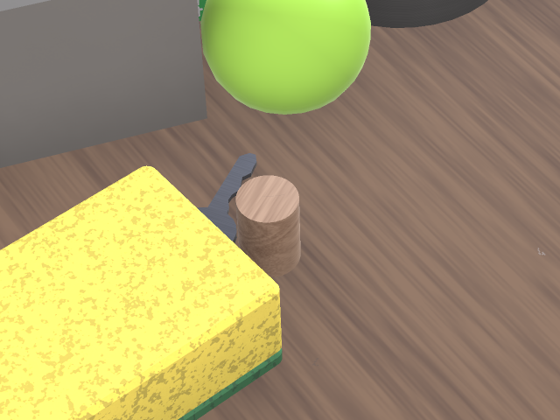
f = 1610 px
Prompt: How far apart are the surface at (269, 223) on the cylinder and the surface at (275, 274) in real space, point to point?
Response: Roughly 28 mm.

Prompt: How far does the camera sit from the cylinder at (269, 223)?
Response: Roughly 546 mm.

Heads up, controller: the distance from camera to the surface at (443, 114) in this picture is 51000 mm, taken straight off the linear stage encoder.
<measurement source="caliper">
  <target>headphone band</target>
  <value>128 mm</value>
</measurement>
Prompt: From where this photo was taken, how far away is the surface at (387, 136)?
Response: Roughly 612 mm.

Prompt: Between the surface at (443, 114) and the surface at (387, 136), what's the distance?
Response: Roughly 25 mm.

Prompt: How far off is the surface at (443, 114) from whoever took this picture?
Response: About 619 mm, going by the photo. Is 51000 mm a typo?

